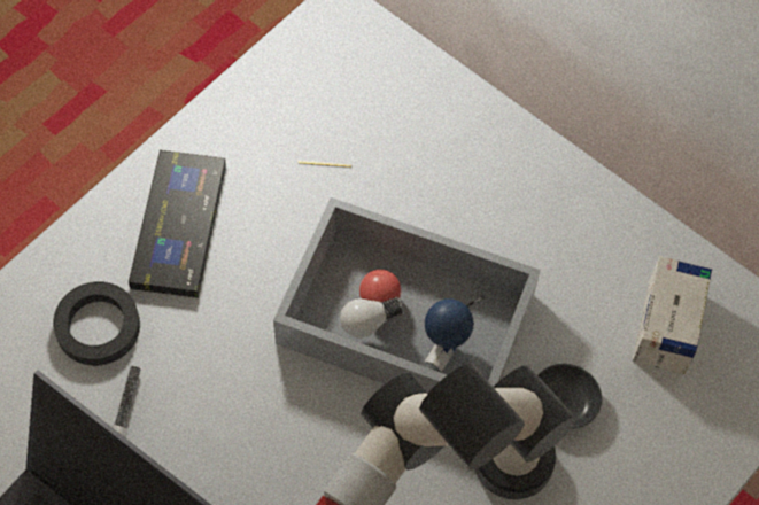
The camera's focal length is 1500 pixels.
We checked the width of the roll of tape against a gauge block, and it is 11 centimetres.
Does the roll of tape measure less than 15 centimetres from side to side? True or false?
True
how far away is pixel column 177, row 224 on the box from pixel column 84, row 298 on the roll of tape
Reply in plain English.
Straight-line distance, pixel column 84, row 298 on the roll of tape to pixel column 177, row 224 on the box: 16 centimetres.
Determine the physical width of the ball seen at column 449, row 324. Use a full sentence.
In reality, the ball seen at column 449, row 324 is 6 centimetres wide.
